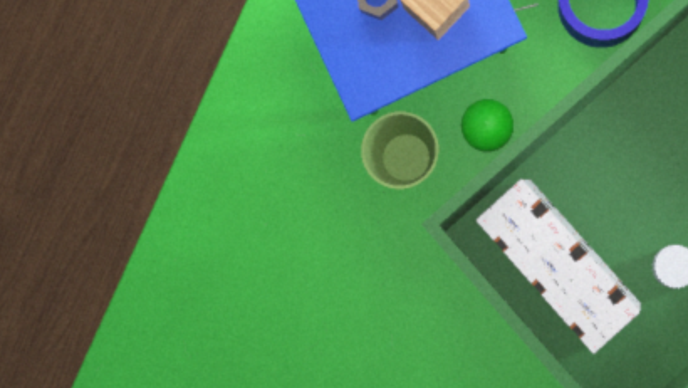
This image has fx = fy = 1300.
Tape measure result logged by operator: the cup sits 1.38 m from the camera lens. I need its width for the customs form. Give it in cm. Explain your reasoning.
Distance = 138.0 cm, as given
Edge pixels: (361, 149), (437, 149)
Span in the image = 437 - 361 = 76 px
Physical span = distance * span in the image / focal length = 138.0 * 76 / 1300 = 8.1 cm
